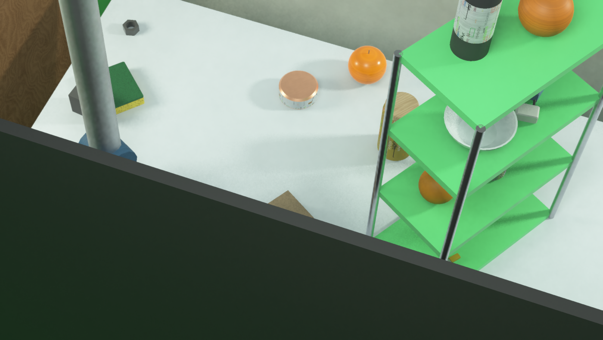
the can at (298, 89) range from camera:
2.21 metres
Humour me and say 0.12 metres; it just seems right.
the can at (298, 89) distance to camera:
2.21 metres
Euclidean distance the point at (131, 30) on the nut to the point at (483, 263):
0.93 metres
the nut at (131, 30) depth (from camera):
2.32 metres
